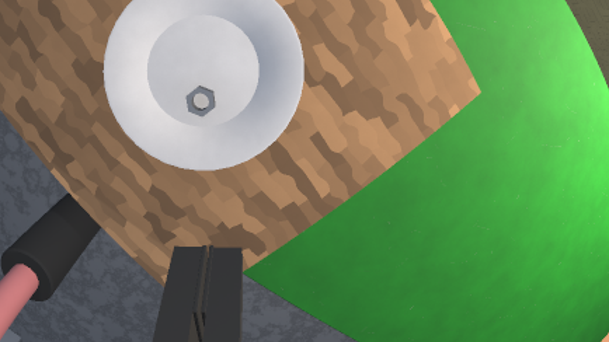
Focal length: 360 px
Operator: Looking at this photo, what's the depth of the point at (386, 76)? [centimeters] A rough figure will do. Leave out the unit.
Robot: 36
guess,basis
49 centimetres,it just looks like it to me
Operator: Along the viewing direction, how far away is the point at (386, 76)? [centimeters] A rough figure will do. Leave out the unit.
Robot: 36
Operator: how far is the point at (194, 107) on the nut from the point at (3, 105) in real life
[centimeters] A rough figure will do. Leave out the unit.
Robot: 24
